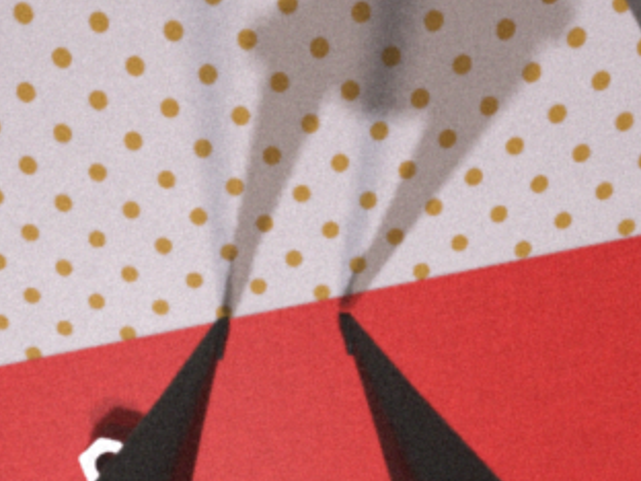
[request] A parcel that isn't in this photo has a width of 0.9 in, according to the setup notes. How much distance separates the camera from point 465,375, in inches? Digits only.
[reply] 7.1
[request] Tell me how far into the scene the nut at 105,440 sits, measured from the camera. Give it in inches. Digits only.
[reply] 6.3
